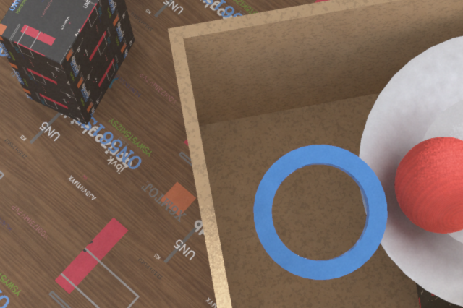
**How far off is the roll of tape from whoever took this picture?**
about 95.6 centimeters

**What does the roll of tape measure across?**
about 10.3 centimeters

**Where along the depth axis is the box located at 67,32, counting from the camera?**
about 101.8 centimeters

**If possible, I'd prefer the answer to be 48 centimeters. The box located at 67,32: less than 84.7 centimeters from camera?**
nope

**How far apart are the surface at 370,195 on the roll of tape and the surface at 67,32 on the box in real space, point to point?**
about 28.4 centimeters

